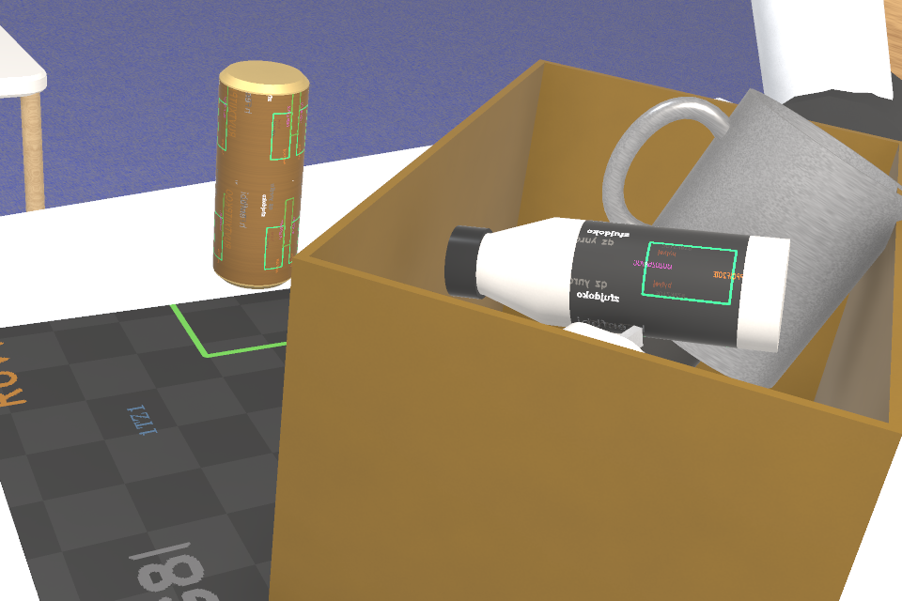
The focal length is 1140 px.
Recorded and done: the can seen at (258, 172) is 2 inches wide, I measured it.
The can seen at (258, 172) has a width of 2 inches.
